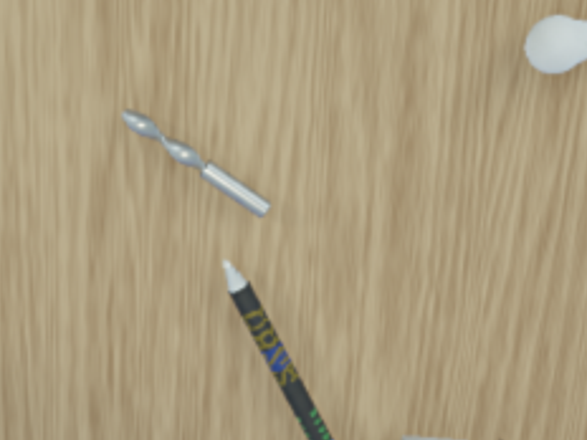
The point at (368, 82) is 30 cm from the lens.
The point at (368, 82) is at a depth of 30 cm.
